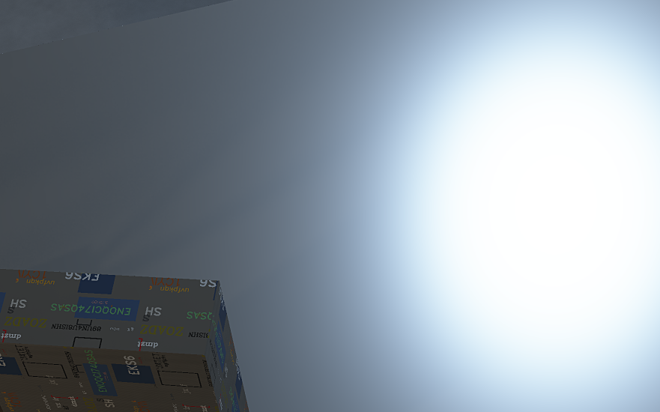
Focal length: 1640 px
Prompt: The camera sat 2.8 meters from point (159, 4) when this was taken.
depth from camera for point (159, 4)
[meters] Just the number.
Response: 2.8

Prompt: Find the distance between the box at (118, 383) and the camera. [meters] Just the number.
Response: 1.157

